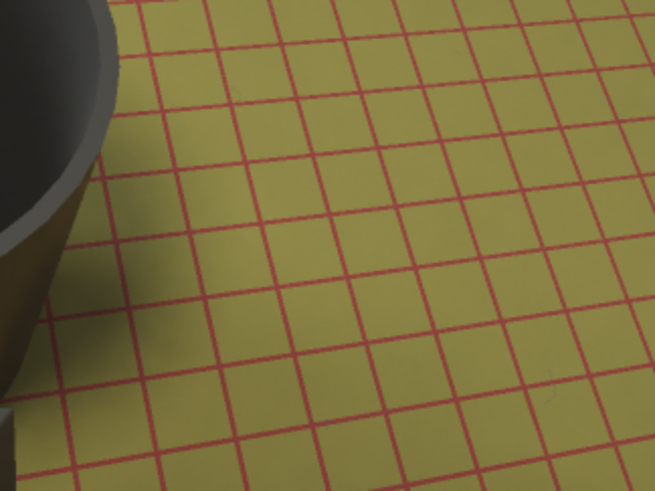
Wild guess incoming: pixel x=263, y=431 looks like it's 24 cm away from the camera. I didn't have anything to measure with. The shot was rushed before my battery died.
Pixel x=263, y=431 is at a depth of 29 cm.
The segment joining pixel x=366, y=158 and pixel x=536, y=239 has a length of 5 cm.
